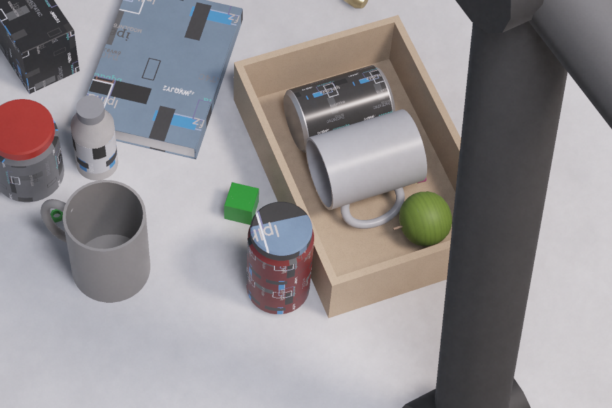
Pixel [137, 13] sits 1.938 m from the camera.
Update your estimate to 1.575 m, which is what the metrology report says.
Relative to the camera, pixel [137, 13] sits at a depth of 1.575 m.
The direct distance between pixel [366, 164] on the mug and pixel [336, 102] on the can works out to 0.079 m.
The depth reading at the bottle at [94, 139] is 1.445 m.
